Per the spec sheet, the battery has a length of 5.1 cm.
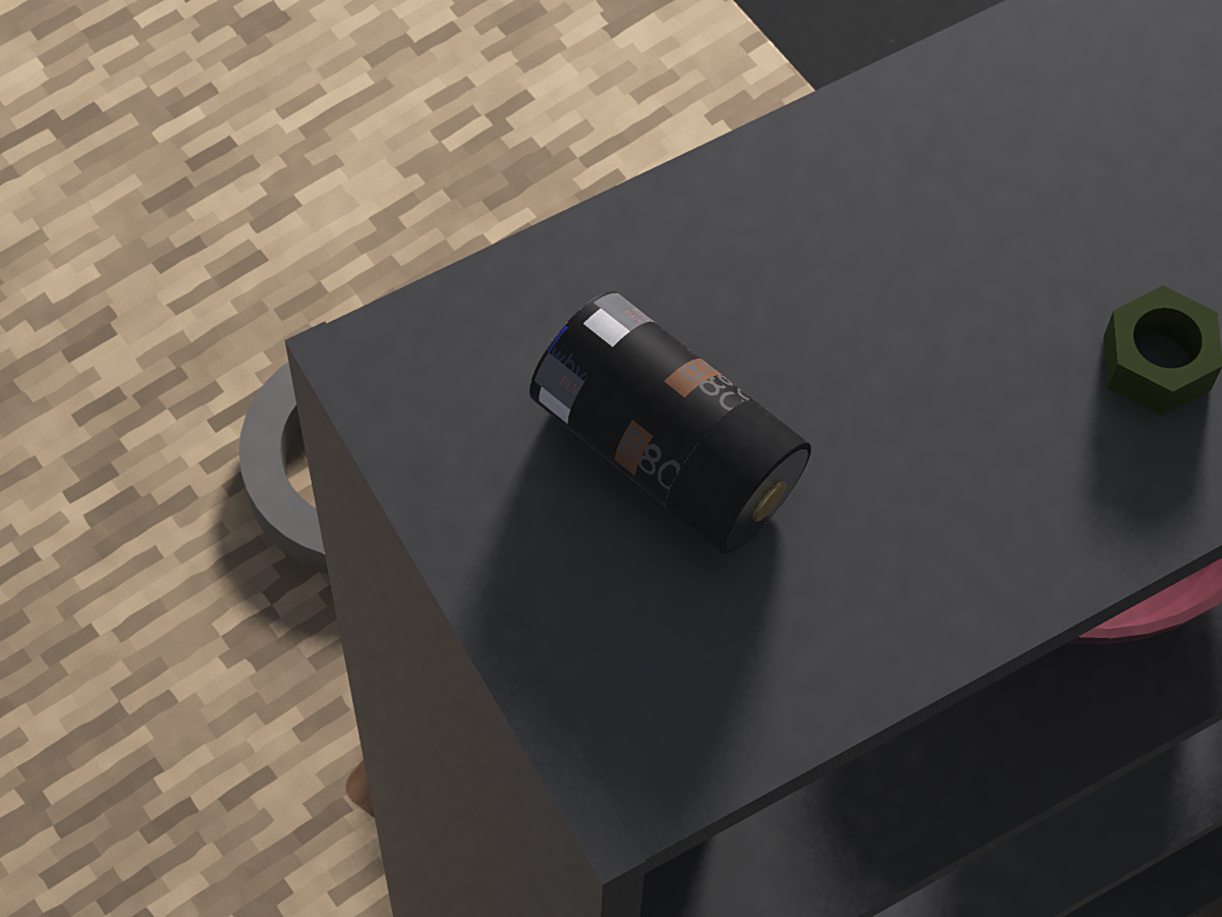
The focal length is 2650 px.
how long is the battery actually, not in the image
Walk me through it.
Physical span = 5.1 cm, as given
No estimate is needed, so the answer is 5.1 cm.
